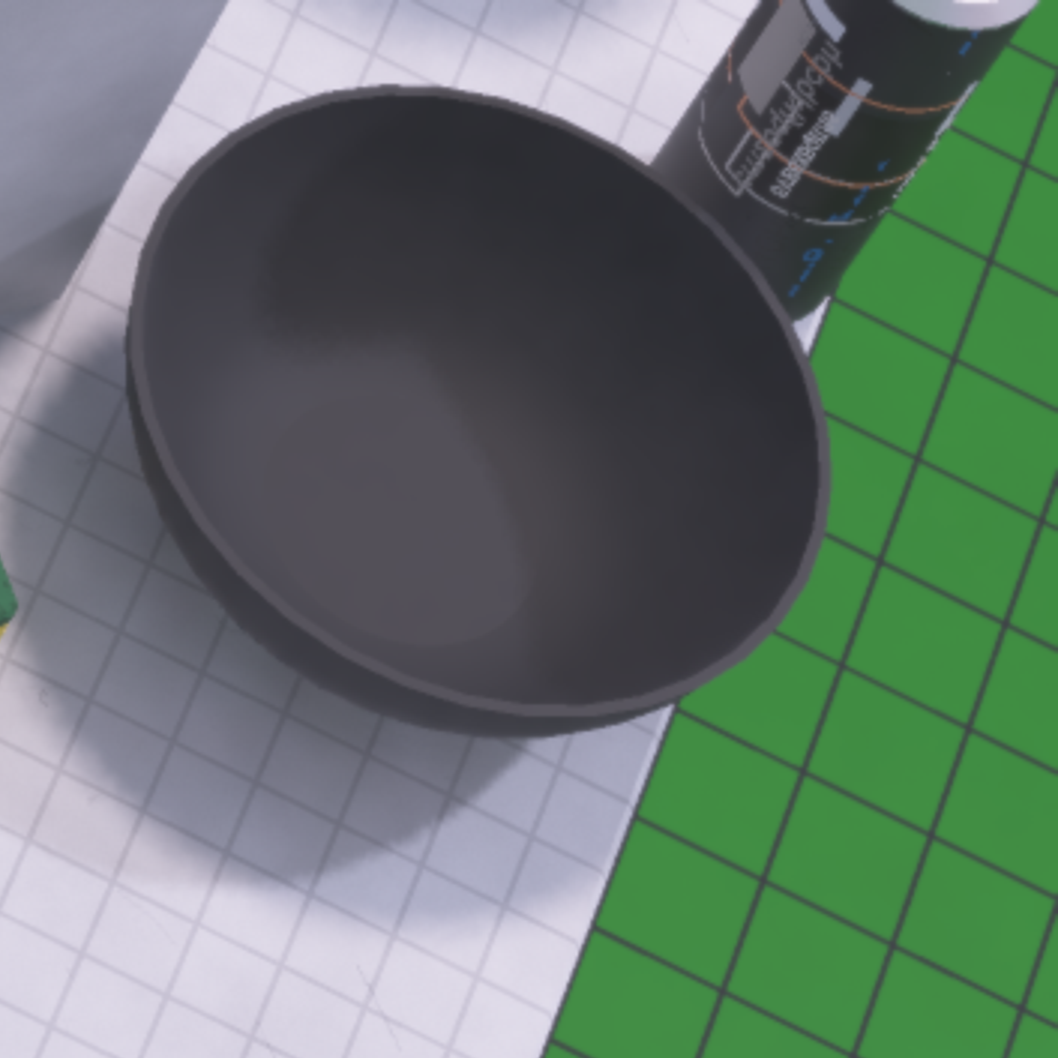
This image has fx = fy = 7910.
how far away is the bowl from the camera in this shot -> 6.1 ft
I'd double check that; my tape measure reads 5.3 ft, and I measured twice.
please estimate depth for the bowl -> 5.3 ft
